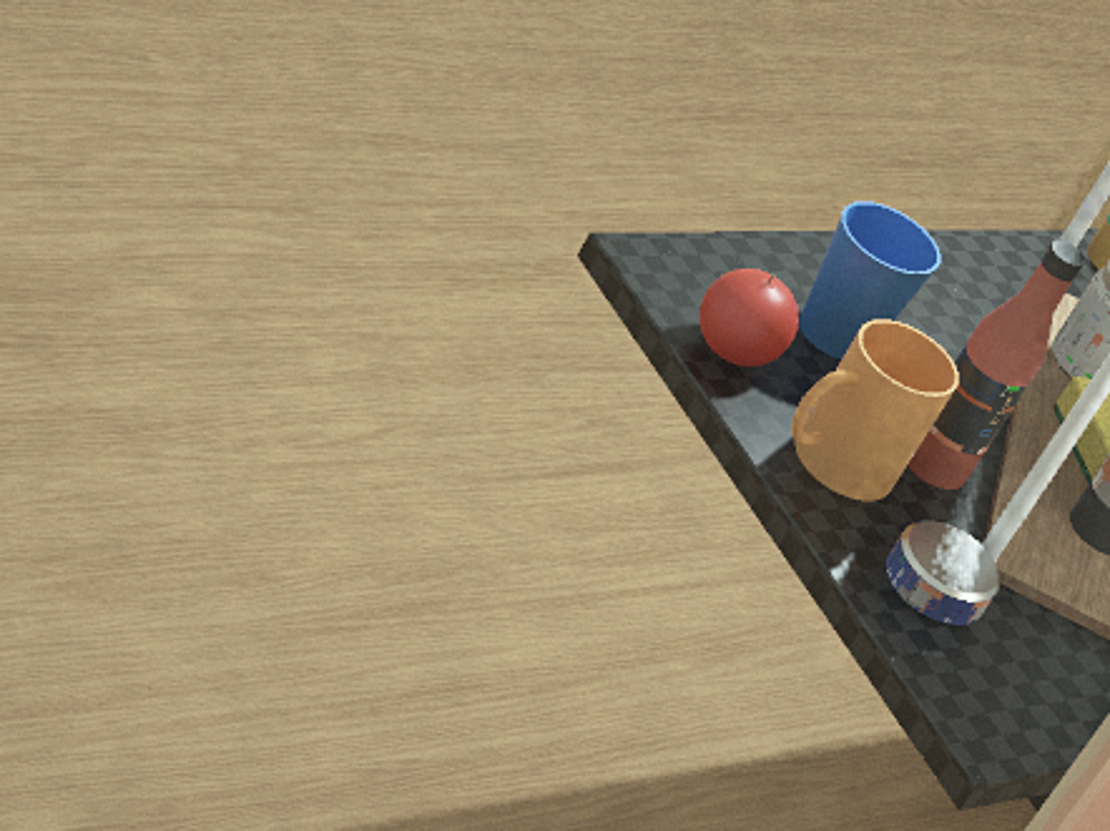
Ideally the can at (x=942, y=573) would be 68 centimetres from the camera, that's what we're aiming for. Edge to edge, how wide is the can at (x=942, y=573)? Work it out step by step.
Distance: about 219.9 cm
Endpoints: (896, 542), (988, 604)
Size in pixels = sqrt((988 - 896)^2 + (604 - 542)^2) = 111 px
Focal length: about 2890 px
Physical size = distance * size in pixels / focal length = 219.9 * 111 / 2890 = 8.4 cm
